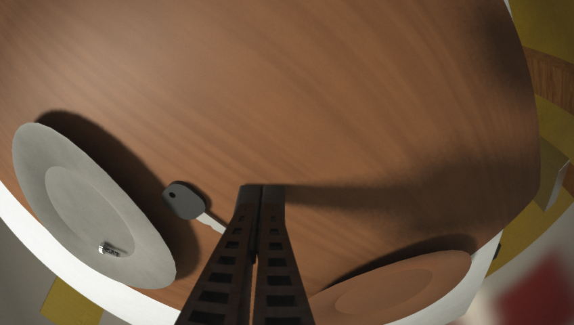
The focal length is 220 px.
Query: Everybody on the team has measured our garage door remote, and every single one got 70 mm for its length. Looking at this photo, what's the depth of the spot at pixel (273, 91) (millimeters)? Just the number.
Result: 82
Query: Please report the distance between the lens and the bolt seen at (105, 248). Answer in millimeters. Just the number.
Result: 132
